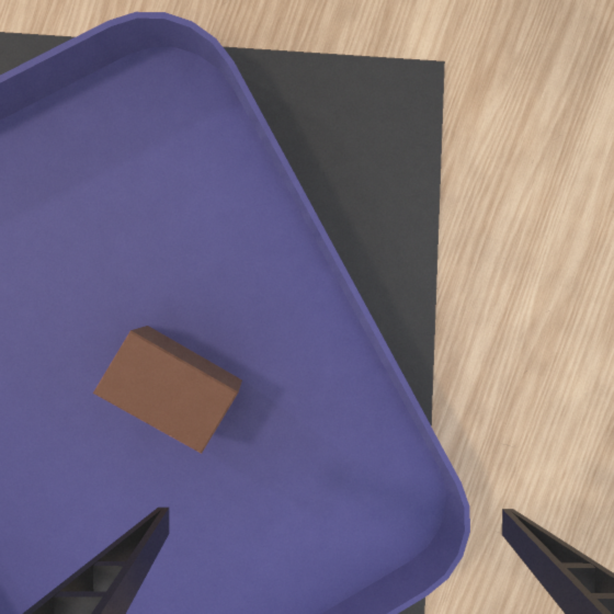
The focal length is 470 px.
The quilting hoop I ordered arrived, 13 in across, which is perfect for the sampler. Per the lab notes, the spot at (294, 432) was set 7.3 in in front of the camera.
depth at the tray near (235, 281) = 7.1 in
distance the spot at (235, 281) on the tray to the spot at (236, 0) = 4.3 in
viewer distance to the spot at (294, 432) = 7.3 in
